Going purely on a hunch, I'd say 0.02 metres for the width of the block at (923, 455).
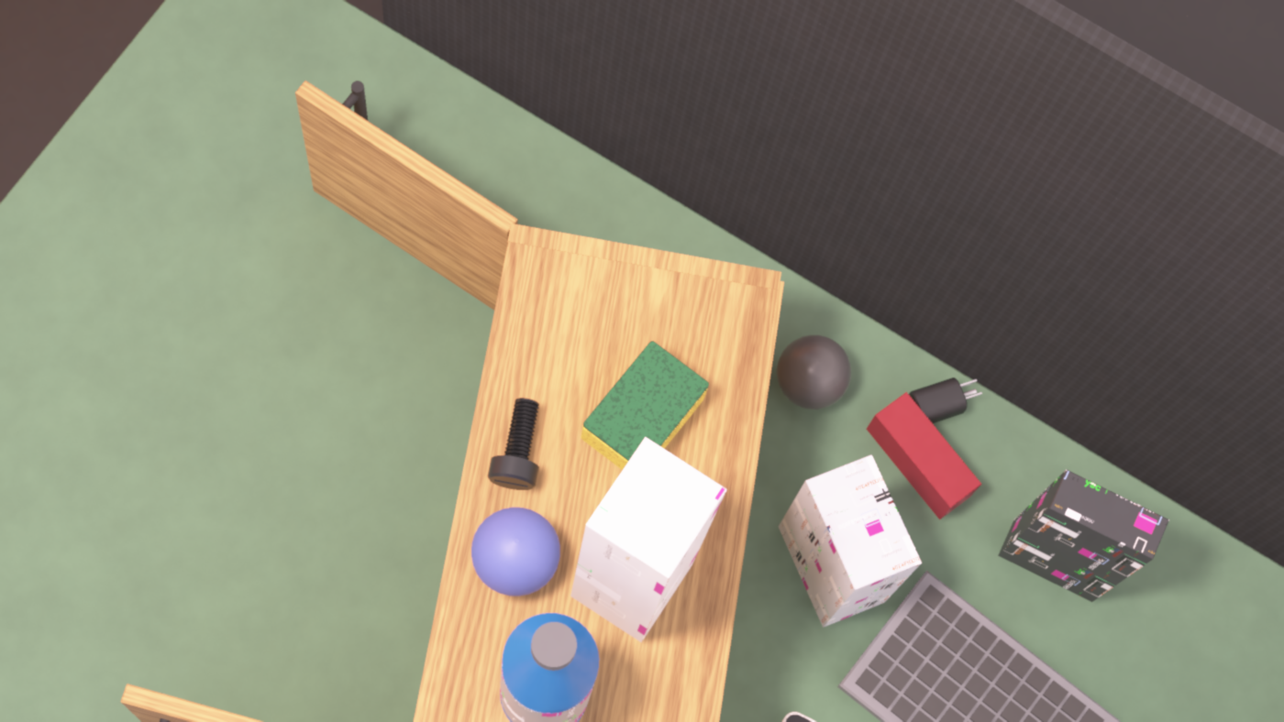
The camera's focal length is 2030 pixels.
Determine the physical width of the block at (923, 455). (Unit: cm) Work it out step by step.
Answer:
Depth ~ 178.7 cm
Opposite edges: (901, 473), (944, 438)
Size in pixels = sqrt((944 - 901)**2 + (473 - 438)**2) = 55 px
Physical size = depth * size in pixels / focal length = 178.7 * 55 / 2030 = 4.8 cm
